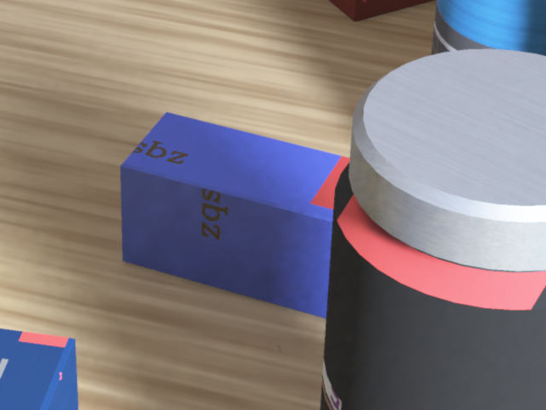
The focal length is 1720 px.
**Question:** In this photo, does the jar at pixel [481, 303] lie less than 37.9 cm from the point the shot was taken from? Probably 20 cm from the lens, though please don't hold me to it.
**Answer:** Yes

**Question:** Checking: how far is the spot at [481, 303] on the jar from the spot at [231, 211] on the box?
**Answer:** 19.3 cm

